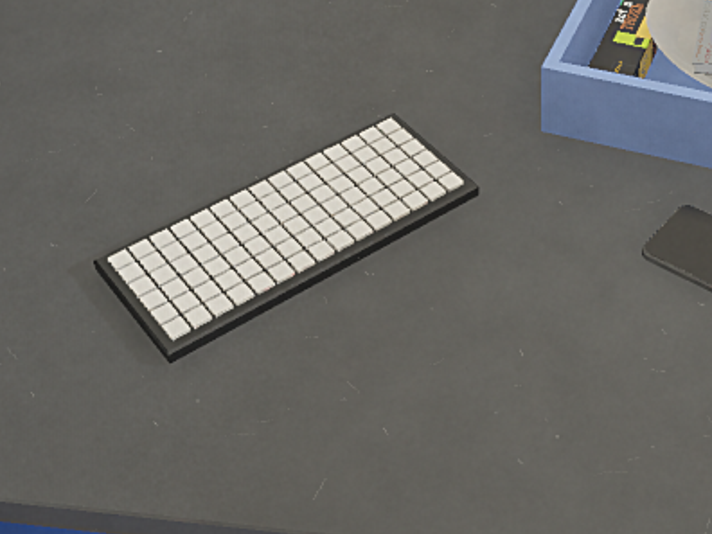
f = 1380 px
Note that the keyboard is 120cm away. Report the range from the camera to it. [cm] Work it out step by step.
Depth ≈ 120.0 cm, as given
There's nothing to calculate: the depth is 120.0 cm.
